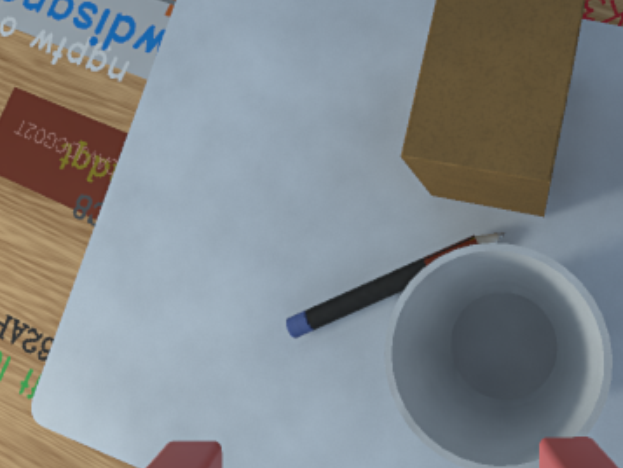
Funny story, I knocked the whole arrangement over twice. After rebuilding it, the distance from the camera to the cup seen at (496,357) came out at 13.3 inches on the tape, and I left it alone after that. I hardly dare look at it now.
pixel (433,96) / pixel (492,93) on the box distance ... 1 inch.
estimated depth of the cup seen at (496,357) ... 13.3 inches.
